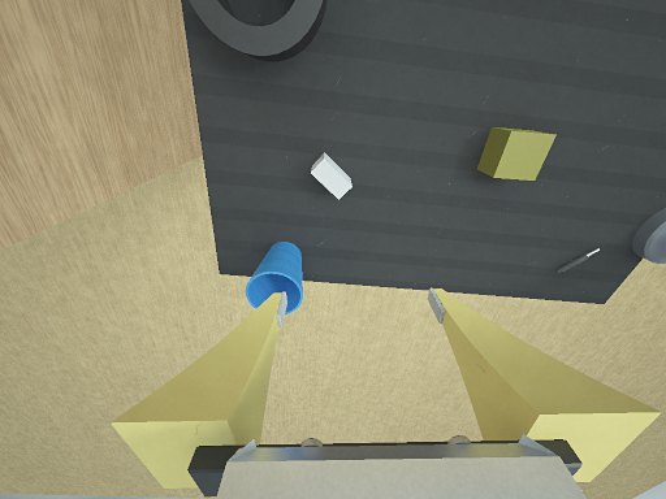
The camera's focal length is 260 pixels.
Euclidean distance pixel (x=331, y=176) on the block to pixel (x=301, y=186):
5.6 cm
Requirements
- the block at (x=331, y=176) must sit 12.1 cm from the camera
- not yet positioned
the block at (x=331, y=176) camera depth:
29.4 cm
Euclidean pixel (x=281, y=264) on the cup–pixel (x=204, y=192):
116.6 cm
